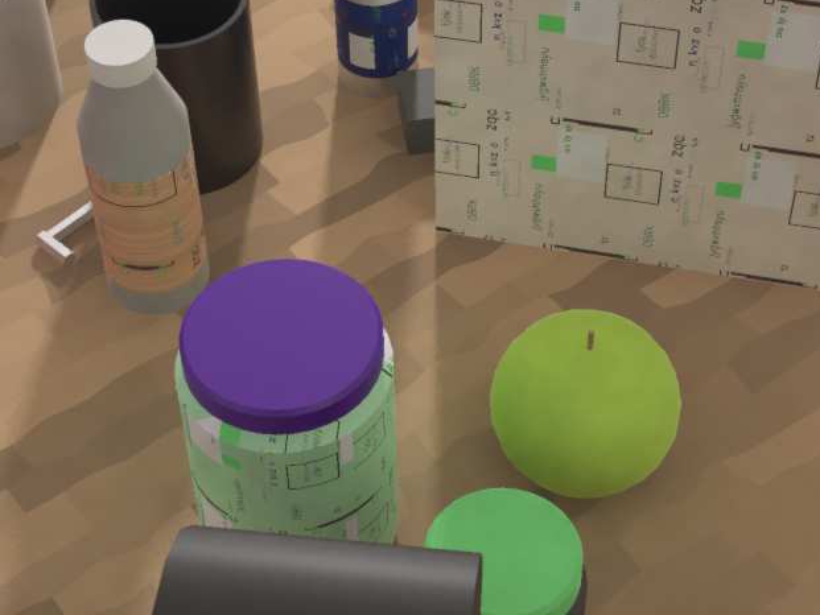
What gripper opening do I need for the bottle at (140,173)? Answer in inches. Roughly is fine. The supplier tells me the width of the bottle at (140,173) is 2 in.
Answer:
2
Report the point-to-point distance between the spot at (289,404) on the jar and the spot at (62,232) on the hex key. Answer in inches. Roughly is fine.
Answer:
11
